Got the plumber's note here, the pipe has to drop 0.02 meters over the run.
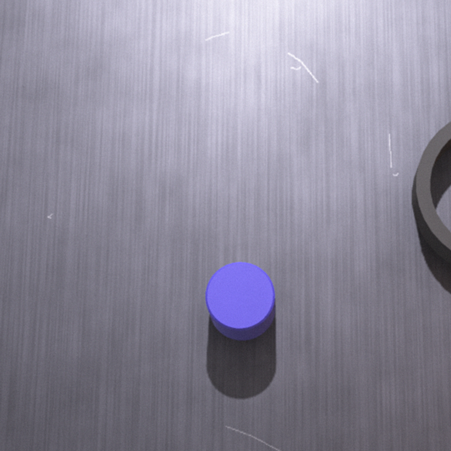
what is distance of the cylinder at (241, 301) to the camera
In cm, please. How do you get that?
Physical size ≈ 3.6 cm
Endpoints: (208, 312), (274, 290)
Apparent size = √((274 − 208)² + (312 − 290)²) = 70 px
Focal length ≈ 1150 px
Distance from the camera = focal length × physical size / apparent size = 1150 × 3.6 / 70 = 59.1 cm
